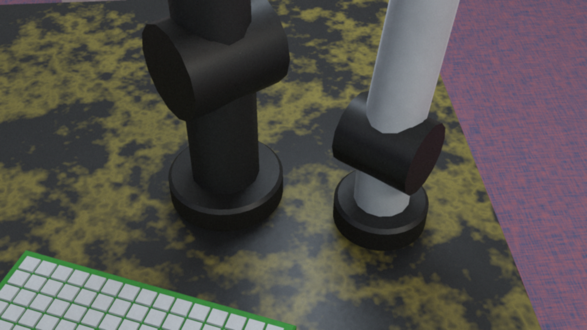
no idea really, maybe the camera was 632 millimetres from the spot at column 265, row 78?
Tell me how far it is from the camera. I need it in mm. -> 681 millimetres
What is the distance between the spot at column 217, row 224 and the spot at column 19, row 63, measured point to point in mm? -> 450 millimetres
